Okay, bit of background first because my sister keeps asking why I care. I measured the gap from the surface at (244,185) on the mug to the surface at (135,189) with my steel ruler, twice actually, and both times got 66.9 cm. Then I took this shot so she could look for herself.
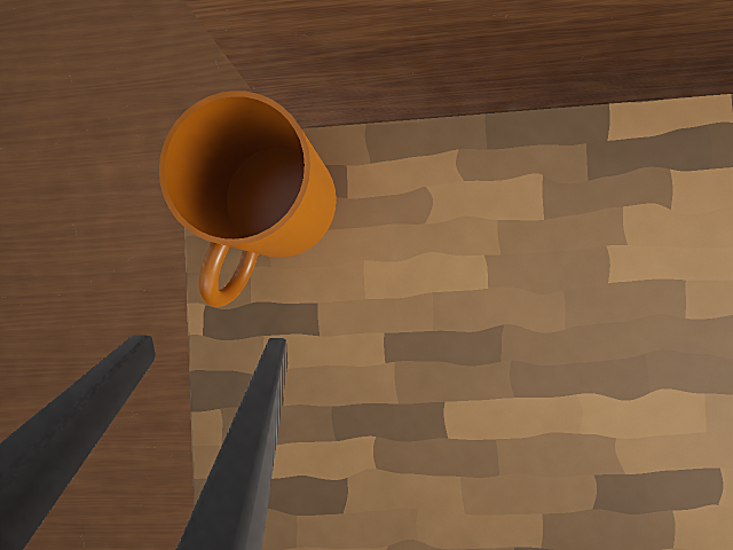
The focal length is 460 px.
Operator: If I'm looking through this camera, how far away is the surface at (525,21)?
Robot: 34 cm
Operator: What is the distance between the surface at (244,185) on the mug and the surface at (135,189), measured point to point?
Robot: 66.9 cm
